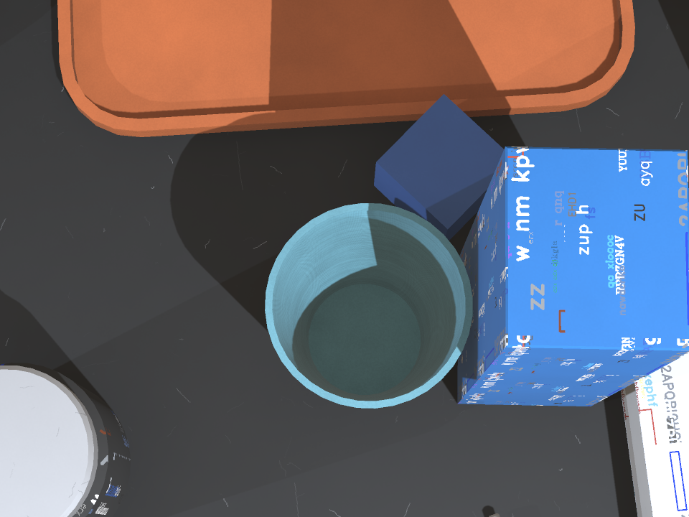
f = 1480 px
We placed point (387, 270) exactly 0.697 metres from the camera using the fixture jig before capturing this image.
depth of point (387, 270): 0.697 metres
